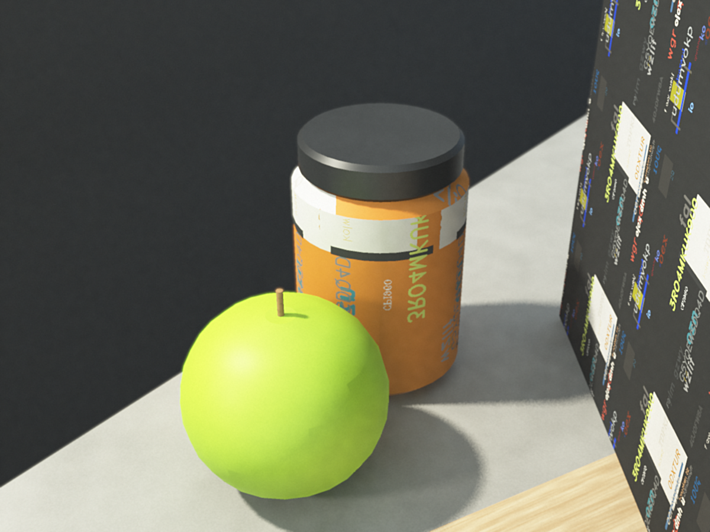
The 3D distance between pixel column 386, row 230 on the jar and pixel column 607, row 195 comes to 3.6in.
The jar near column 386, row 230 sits 13in from the camera.
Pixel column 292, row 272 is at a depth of 32.8in.
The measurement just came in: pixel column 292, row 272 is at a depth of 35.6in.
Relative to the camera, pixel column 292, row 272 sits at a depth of 35.6in.
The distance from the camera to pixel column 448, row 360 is 16.3in.
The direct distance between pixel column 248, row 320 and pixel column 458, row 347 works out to 5.7in.
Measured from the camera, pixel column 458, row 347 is 17.5in away.
